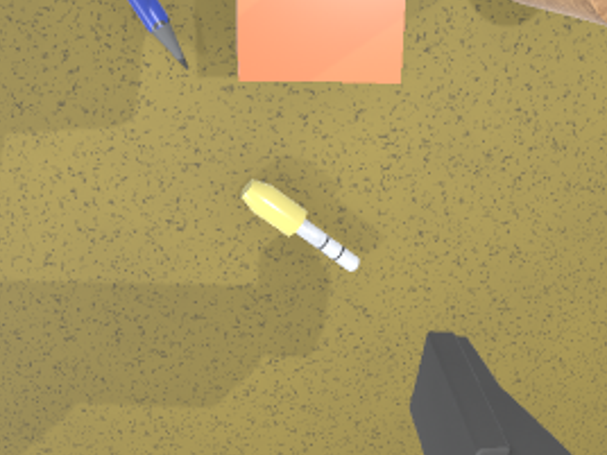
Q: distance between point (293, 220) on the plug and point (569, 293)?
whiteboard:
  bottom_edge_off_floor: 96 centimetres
roughly 13.6 centimetres
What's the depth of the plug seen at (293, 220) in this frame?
roughly 21.7 centimetres
